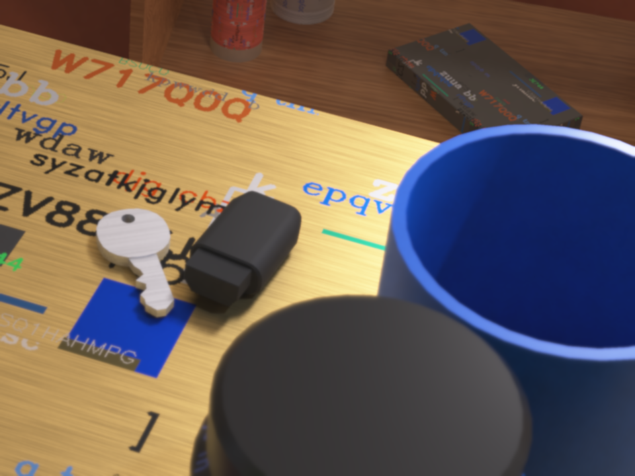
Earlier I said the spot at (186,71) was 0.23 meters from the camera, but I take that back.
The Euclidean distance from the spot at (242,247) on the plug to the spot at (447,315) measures 0.14 meters.
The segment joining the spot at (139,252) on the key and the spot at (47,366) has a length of 0.05 meters.
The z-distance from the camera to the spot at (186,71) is 1.63 meters.
